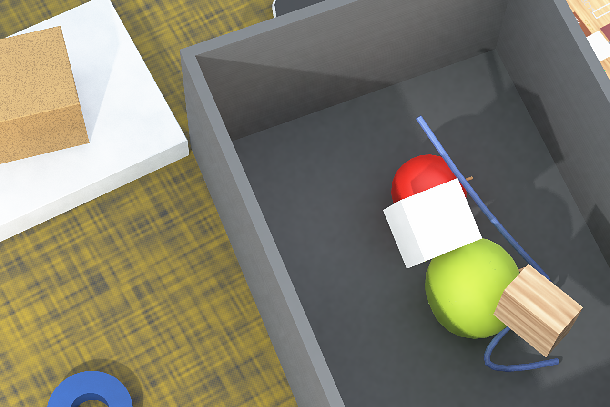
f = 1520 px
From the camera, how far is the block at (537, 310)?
The block at (537, 310) sits 1148 mm from the camera.
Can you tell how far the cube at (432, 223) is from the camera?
The distance between the lens and the cube at (432, 223) is 1161 mm.
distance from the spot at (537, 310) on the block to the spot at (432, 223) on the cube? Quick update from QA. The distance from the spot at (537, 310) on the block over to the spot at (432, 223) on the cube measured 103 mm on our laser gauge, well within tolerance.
Measured point to point, the spot at (537, 310) on the block and the spot at (432, 223) on the cube are 103 mm apart.
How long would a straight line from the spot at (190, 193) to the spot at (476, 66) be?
Measured in 3D, the distance from the spot at (190, 193) to the spot at (476, 66) is 284 mm.
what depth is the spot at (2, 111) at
The spot at (2, 111) is at a depth of 1230 mm.
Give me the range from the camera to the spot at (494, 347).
Relative to the camera, the spot at (494, 347) sits at a depth of 1261 mm.
